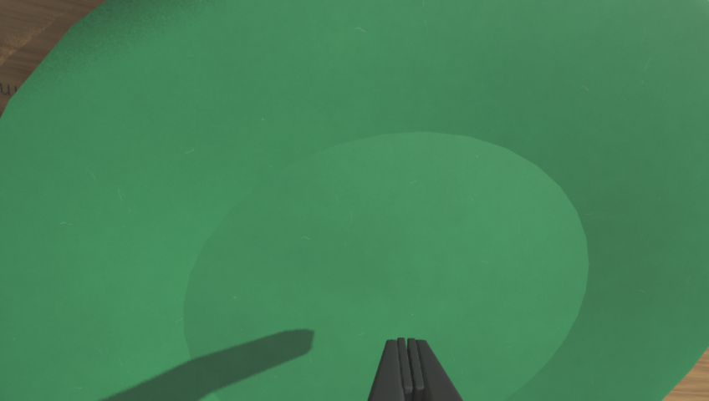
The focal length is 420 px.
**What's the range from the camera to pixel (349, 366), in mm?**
169 mm

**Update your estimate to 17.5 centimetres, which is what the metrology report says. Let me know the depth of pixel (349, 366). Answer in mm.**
175 mm

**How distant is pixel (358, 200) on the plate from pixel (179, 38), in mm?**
69 mm

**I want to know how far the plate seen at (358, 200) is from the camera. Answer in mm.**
138 mm

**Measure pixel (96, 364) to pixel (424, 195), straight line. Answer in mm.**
128 mm

